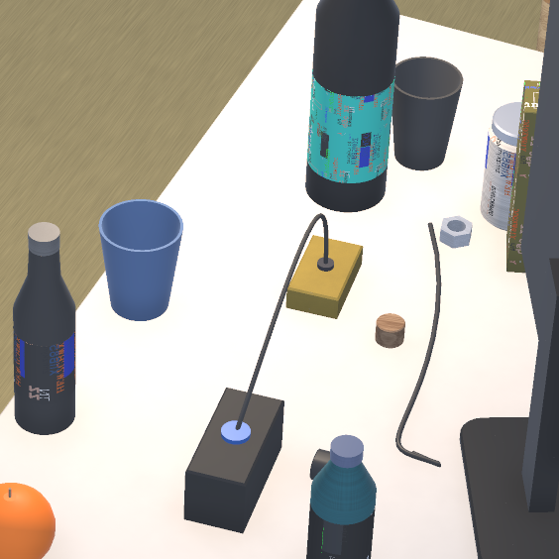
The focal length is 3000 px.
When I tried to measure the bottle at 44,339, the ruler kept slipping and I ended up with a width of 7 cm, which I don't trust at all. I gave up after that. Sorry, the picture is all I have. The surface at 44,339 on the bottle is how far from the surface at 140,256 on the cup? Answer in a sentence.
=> The surface at 140,256 on the cup and the surface at 44,339 on the bottle are 19 cm apart.
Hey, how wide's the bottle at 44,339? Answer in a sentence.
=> The bottle at 44,339 has a width of 6 cm.
